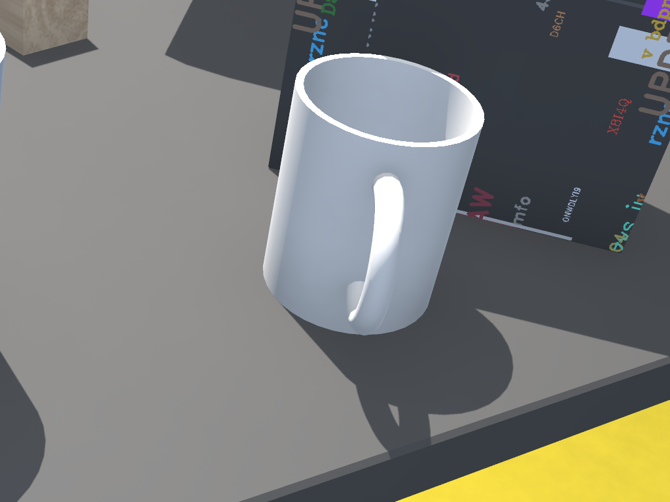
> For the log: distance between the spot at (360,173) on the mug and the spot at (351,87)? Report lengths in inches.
2.5 inches
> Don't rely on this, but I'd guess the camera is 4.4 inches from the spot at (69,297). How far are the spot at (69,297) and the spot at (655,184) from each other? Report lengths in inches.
12.4 inches
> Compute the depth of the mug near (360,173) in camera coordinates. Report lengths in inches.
13.4 inches
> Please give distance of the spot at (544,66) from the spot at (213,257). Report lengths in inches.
6.3 inches
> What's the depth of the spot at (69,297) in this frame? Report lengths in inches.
14.5 inches
